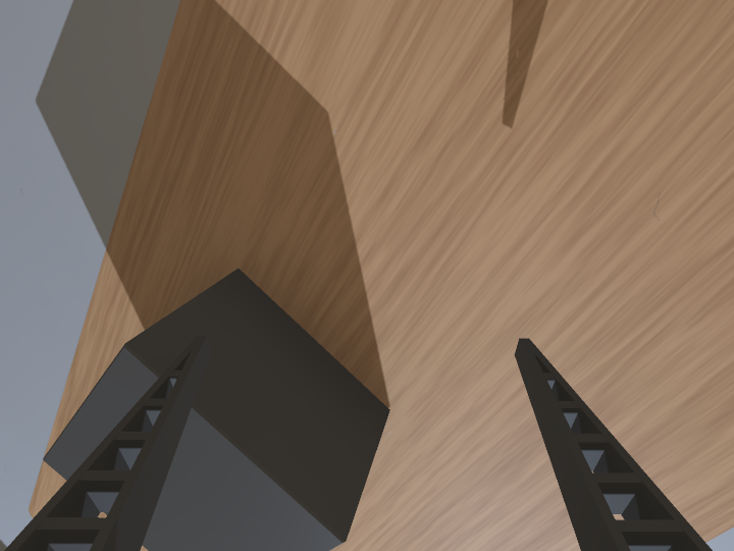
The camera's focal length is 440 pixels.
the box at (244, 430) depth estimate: 16 centimetres.
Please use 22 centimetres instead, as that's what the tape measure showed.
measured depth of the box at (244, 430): 22 centimetres.
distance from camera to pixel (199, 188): 29 centimetres.
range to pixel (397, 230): 26 centimetres.
